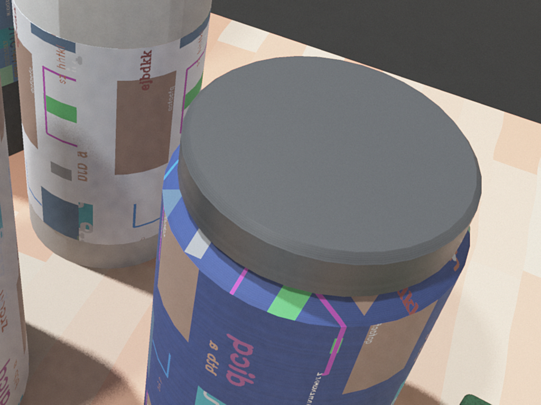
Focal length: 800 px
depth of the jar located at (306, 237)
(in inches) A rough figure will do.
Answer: roughly 7 inches
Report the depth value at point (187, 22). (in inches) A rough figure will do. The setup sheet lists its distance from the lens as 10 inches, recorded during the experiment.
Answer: 10 inches
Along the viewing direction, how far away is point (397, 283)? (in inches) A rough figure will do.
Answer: roughly 7 inches
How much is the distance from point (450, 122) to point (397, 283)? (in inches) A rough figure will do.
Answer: roughly 2 inches
